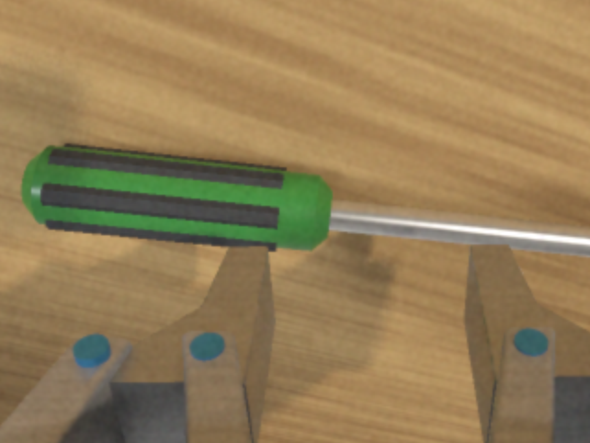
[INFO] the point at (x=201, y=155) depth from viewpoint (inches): 6.2
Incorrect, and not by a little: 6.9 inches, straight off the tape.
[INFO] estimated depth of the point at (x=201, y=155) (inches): 6.9
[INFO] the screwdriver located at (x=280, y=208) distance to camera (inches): 6.5
